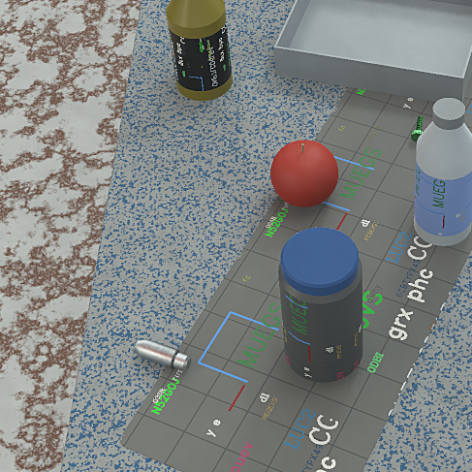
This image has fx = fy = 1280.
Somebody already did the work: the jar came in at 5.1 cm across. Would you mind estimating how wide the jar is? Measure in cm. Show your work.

Physical size = 5.1 cm, as given
So the width is 5.1 cm.
